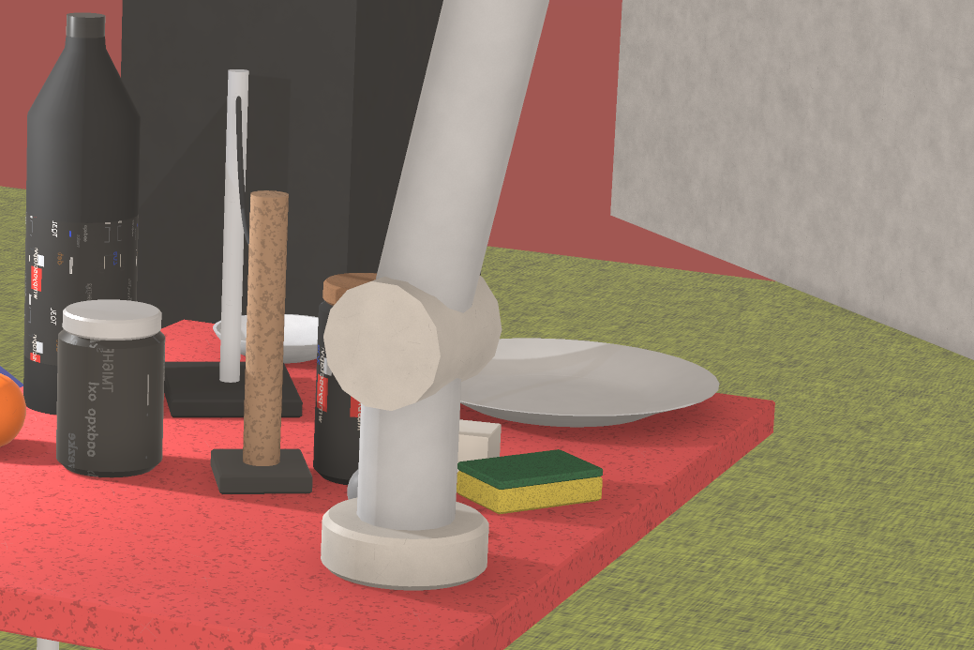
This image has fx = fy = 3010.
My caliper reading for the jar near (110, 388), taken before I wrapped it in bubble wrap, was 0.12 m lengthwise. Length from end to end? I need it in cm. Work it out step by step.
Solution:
True size ≈ 12.0 cm (as stated)
Answer: 12.0 cm
